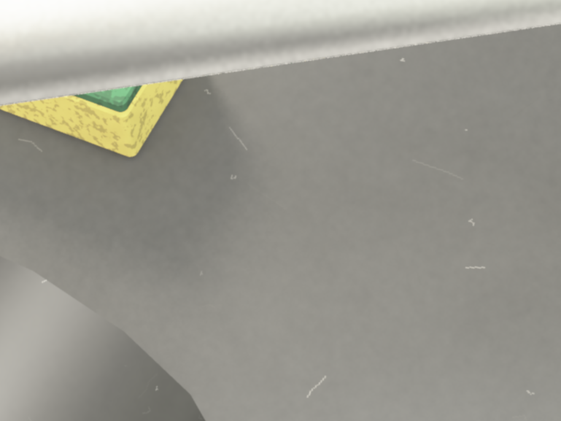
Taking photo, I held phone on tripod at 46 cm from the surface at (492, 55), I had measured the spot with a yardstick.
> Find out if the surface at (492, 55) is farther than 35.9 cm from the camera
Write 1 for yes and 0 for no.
1
